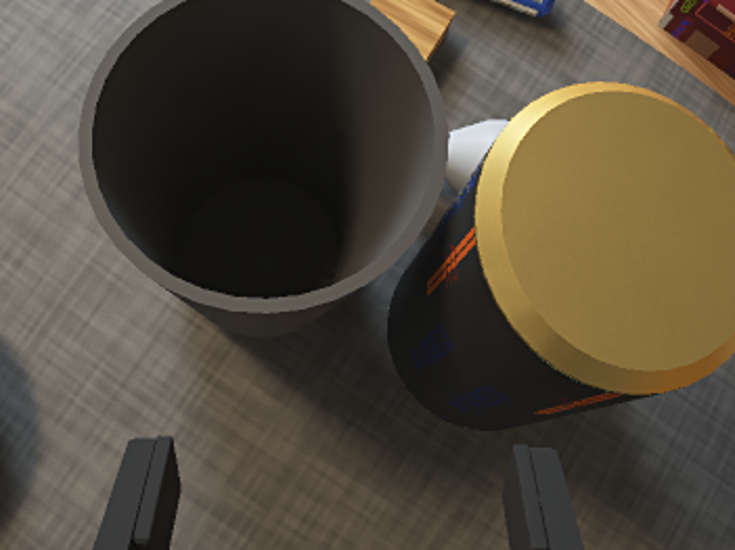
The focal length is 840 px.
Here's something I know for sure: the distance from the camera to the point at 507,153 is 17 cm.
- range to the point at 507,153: 17 cm
